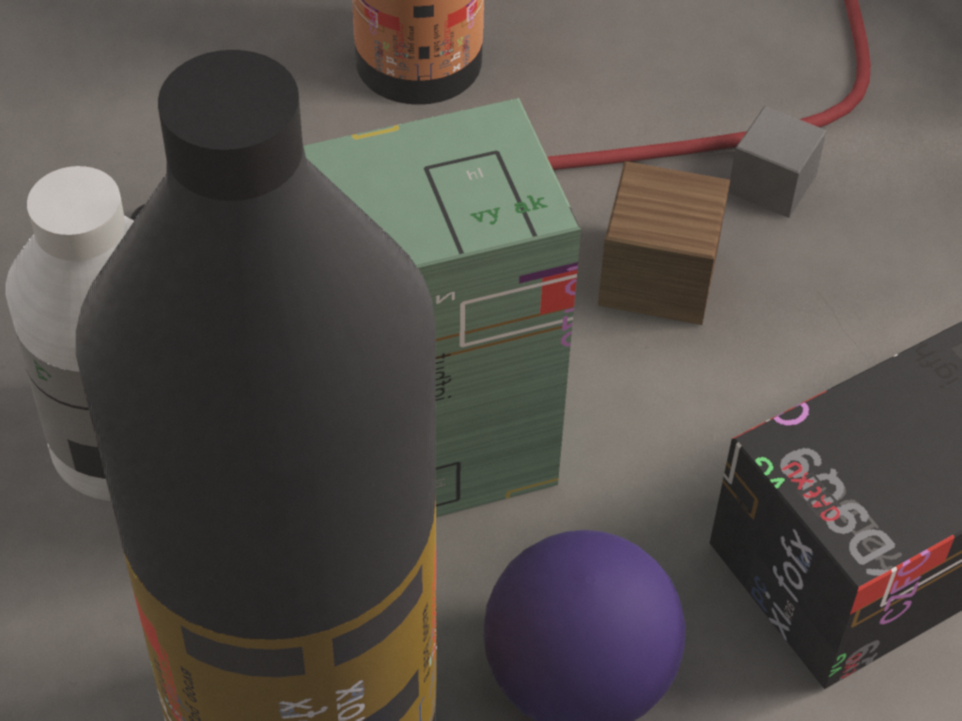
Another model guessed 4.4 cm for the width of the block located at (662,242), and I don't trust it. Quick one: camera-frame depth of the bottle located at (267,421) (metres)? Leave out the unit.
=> 0.439
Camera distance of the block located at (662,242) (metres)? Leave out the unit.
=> 0.741
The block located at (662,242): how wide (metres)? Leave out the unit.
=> 0.043
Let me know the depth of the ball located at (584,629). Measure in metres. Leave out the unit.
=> 0.613
